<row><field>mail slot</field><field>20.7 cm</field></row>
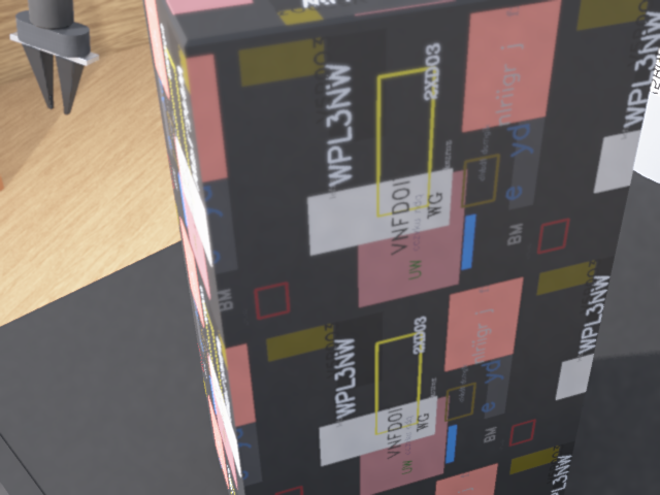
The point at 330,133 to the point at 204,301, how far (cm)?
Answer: 6.2 cm.
